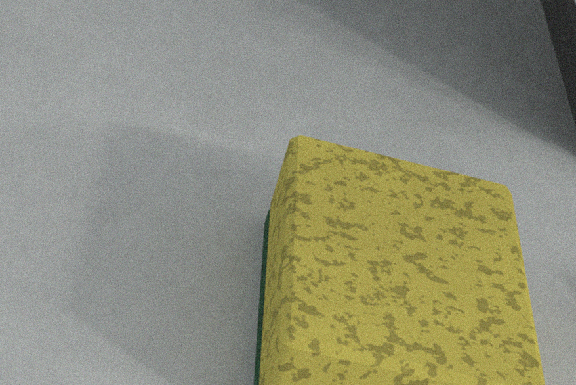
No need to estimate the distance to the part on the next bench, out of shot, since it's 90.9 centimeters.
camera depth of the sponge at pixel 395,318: 39.9 centimeters
